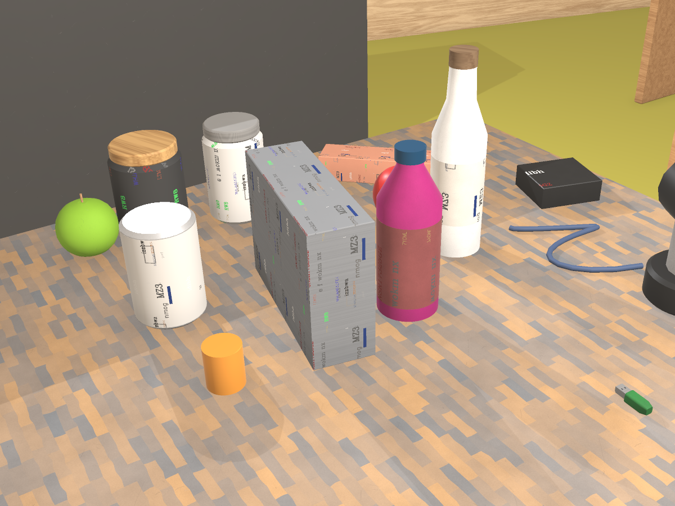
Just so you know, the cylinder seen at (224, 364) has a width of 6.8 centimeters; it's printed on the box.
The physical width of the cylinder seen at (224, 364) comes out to 6.8 centimeters.
